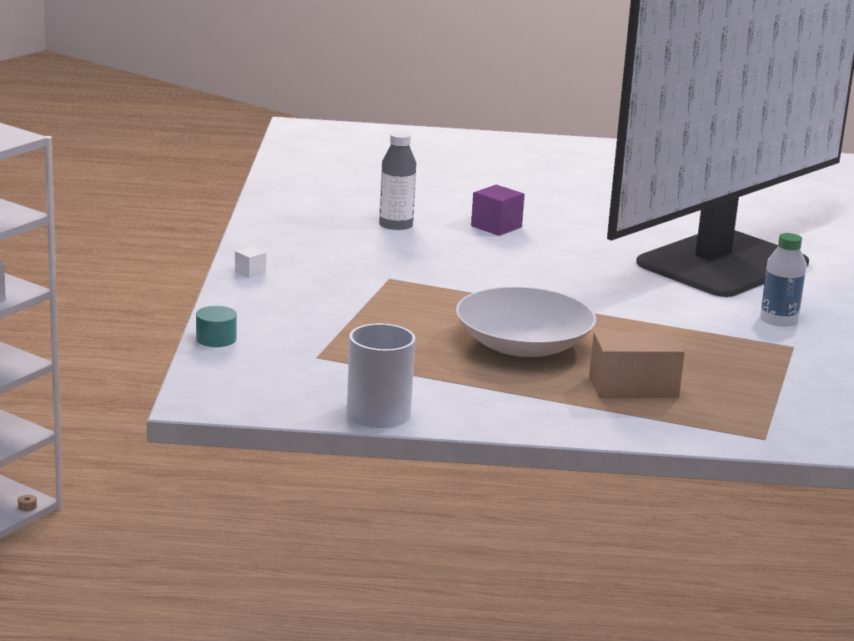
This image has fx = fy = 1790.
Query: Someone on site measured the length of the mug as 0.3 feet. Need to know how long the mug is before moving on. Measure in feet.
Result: It's 0.3 feet long.
